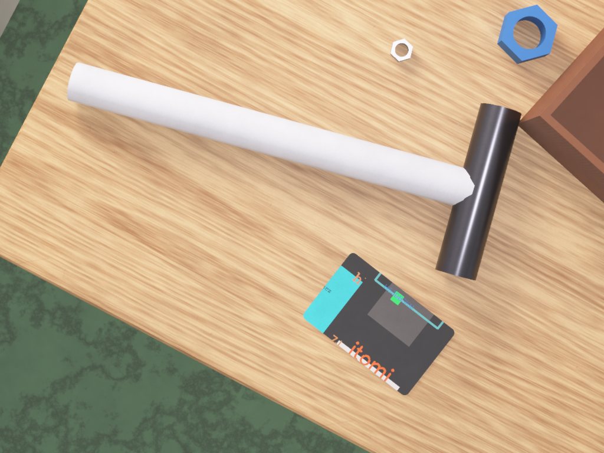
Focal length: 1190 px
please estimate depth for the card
Approximately 776mm.
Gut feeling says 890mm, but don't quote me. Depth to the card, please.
Approximately 776mm.
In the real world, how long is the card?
Approximately 85mm.
